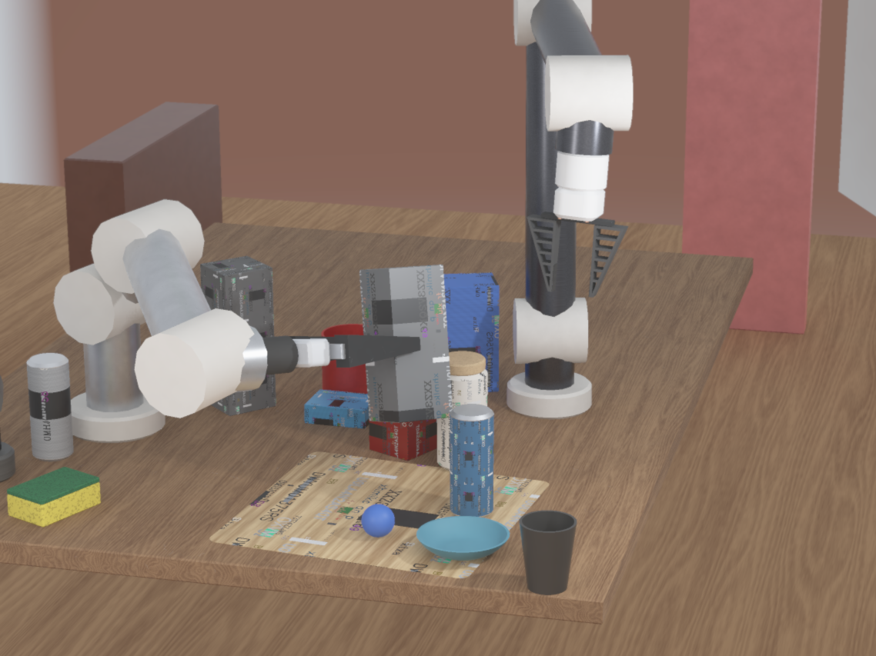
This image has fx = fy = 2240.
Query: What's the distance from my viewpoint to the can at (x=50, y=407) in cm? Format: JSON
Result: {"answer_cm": 288}
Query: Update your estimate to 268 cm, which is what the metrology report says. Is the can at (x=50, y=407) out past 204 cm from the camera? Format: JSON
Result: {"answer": true}
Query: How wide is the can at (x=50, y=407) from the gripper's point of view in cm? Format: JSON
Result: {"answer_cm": 5}
